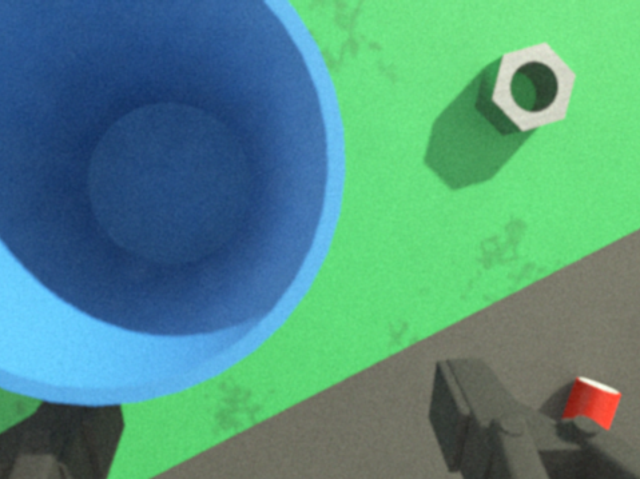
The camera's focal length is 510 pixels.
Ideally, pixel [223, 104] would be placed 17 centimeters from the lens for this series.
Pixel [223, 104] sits 15.2 centimeters from the camera.
